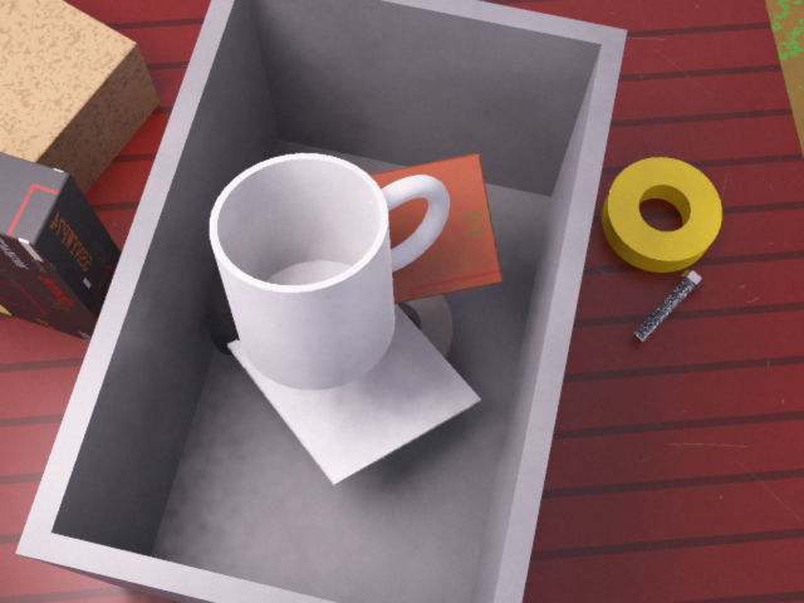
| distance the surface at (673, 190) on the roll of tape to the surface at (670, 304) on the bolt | 0.07 metres |
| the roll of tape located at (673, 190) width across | 0.07 metres |
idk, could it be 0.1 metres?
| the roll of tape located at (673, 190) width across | 0.07 metres |
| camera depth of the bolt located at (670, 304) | 0.62 metres |
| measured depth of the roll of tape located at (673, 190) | 0.64 metres |
